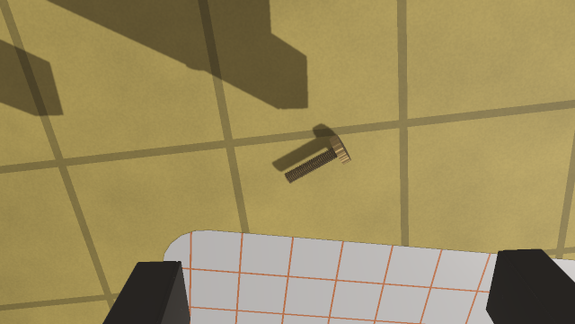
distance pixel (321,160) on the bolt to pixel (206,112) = 4 centimetres
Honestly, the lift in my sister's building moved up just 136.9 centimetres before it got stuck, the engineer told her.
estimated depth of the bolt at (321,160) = 14.2 centimetres
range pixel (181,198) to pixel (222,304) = 4.9 centimetres
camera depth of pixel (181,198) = 15.4 centimetres
